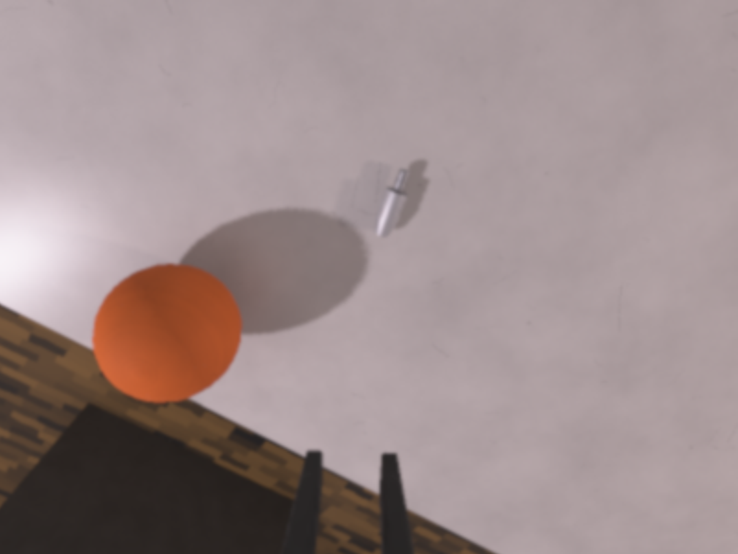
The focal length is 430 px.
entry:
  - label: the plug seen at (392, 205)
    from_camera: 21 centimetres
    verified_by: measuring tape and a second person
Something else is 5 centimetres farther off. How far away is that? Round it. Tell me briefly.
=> Going by the figure you gave, it's 26 centimetres.
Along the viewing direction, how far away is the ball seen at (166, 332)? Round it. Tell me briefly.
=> Measured from the camera, the ball seen at (166, 332) is 18 centimetres away.
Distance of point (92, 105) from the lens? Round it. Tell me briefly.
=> Seen from the camera, point (92, 105) lies at a depth of 20 centimetres.
